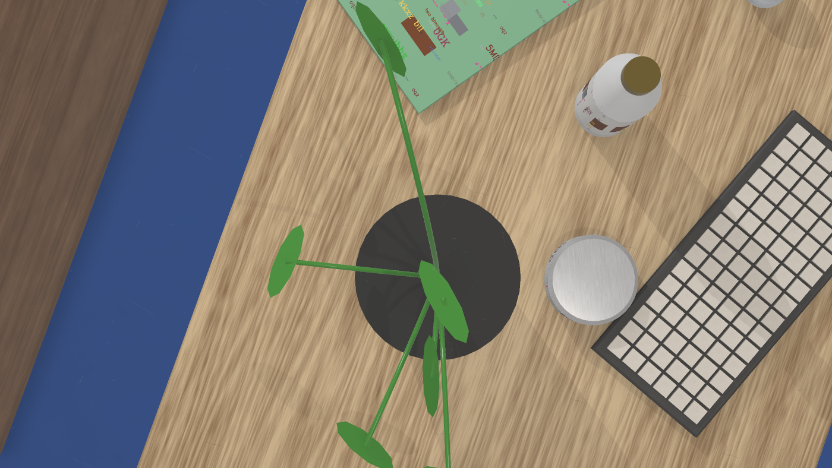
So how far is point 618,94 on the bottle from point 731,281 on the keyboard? 0.244 metres.
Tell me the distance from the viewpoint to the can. 1.024 metres.
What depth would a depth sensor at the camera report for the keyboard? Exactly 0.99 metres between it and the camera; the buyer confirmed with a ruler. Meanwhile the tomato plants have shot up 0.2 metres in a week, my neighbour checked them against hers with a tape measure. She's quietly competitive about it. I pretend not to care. 0.99 metres.
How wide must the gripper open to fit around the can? 0.083 metres.
